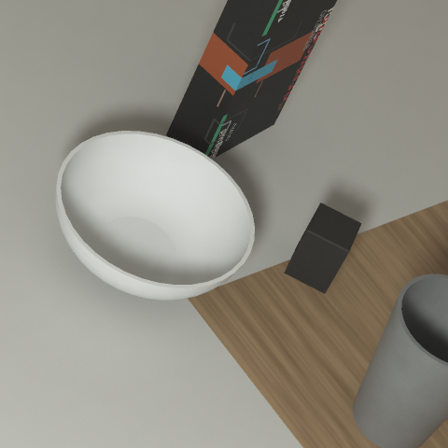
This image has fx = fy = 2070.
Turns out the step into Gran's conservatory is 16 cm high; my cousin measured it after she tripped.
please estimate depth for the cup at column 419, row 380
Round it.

135 cm.

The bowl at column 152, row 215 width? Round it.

I'd estimate 14 cm.

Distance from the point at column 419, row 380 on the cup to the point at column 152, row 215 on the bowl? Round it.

They're about 25 cm apart.

